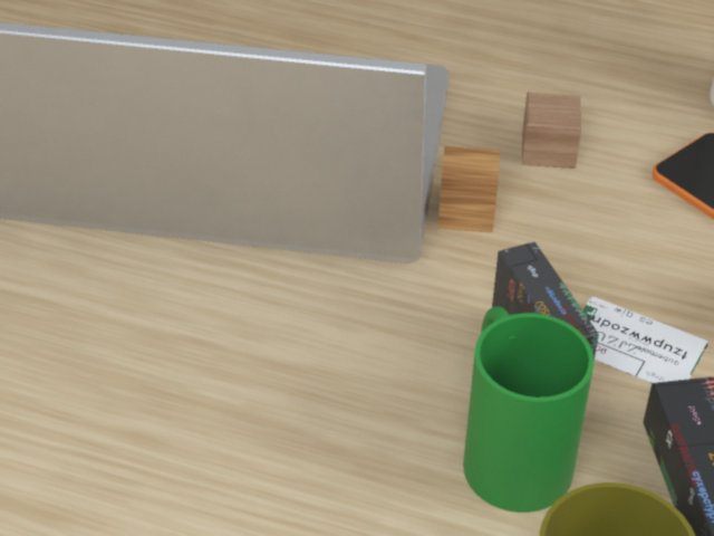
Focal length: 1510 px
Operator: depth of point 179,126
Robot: Around 96.6 centimetres
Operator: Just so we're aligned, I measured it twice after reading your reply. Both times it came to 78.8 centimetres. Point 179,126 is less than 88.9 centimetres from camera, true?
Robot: Yes
